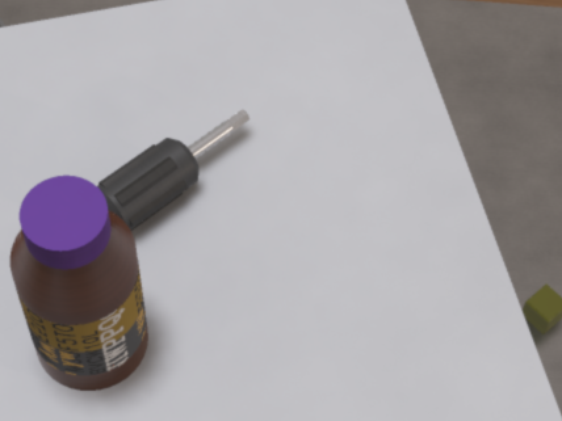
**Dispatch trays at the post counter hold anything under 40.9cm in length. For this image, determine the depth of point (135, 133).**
59cm

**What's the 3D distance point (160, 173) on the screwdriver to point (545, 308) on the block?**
37.1cm

